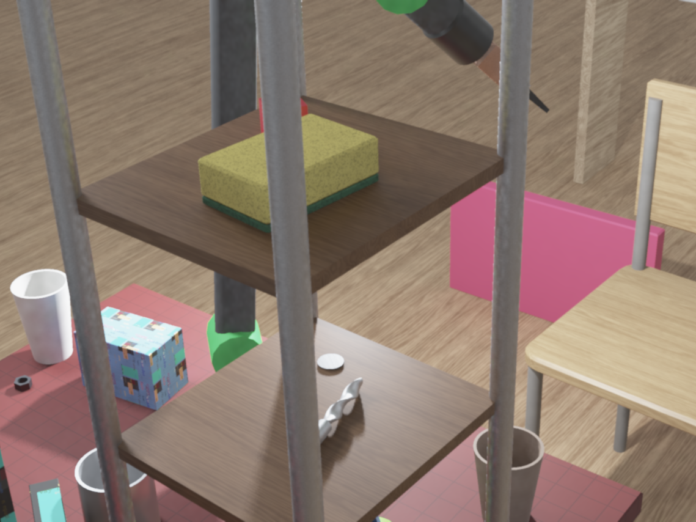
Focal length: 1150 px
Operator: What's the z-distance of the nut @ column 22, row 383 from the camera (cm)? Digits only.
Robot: 142.2
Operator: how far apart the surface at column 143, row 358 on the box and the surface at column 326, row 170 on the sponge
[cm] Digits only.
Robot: 62.8
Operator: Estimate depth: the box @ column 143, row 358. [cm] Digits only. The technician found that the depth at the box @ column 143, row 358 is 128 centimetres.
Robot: 128
